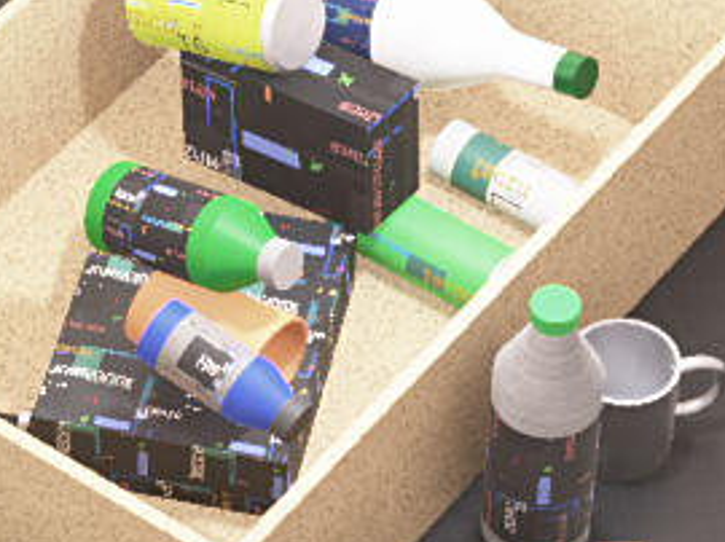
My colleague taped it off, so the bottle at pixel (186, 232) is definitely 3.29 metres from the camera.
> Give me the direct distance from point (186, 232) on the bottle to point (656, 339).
about 0.37 metres
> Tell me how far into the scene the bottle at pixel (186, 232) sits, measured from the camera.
3.29 metres
